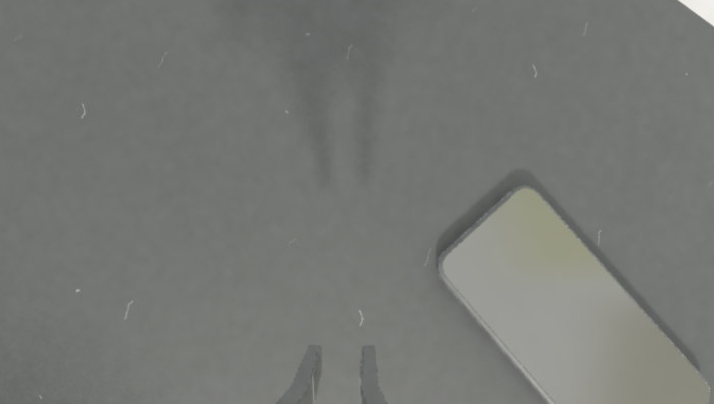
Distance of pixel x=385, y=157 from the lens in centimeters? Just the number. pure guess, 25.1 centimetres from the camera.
24.4

